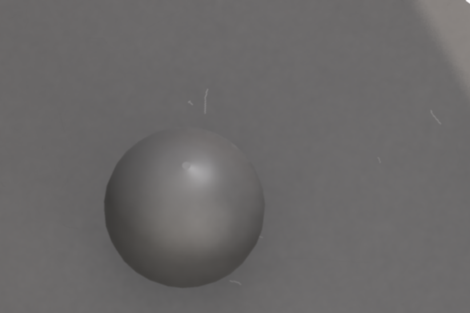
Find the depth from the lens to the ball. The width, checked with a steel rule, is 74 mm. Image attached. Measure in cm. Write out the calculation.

True span ≈ 7.4 cm (your figure)
Opposite edges: (104, 207), (264, 207)
Span in pixels = 264 - 104 = 160 px
Focal length ≈ 2010 px
Distance from the camera = focal length · true span / span in pixels = 2010 · 7.4 / 160 = 93.0 cm
